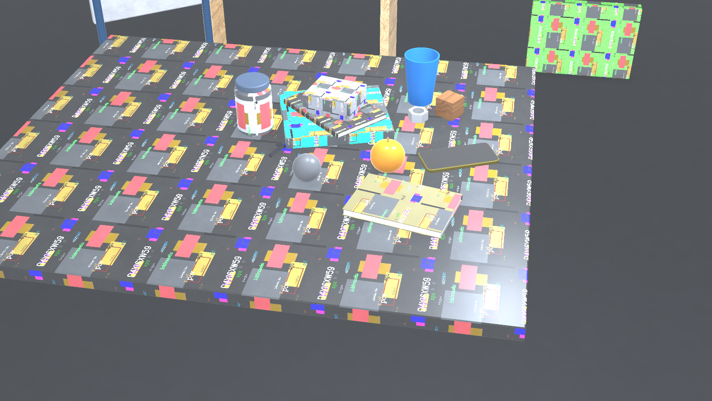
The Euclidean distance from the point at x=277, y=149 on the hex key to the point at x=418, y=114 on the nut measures 0.3 m.
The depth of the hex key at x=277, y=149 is 1.8 m.
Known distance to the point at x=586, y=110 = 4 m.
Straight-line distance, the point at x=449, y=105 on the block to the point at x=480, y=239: 0.4 m.
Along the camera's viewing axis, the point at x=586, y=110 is 4 m out.
